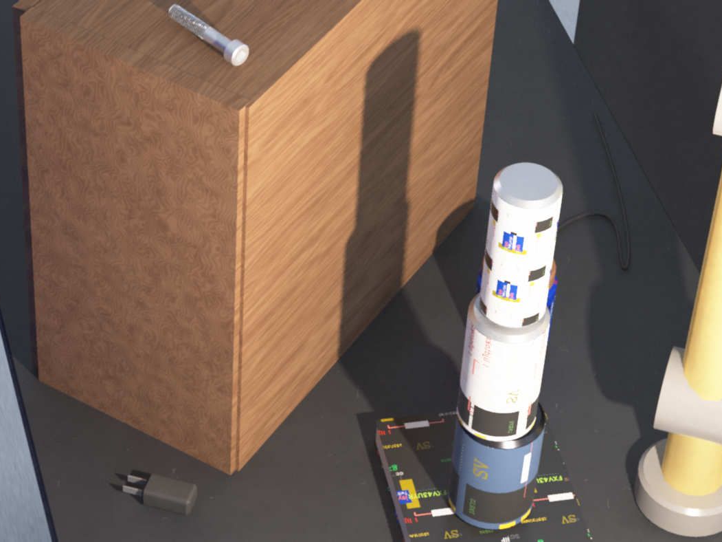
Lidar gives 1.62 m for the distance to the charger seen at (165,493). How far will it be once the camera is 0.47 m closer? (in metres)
1.15
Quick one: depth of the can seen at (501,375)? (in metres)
1.5
